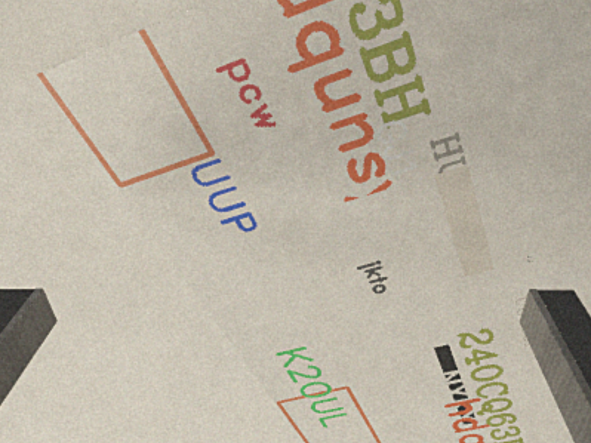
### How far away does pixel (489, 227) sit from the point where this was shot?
130 millimeters.

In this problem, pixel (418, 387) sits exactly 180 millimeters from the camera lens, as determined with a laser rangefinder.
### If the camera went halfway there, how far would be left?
90 millimeters.

